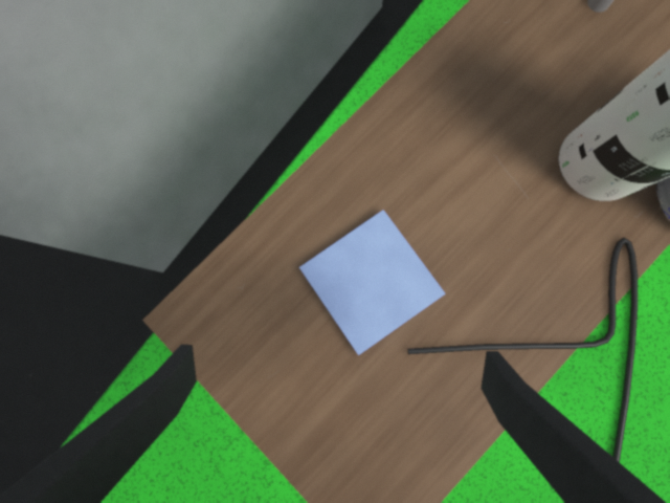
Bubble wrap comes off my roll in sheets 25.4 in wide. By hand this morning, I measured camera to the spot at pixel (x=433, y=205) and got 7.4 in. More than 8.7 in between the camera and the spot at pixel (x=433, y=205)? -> No.
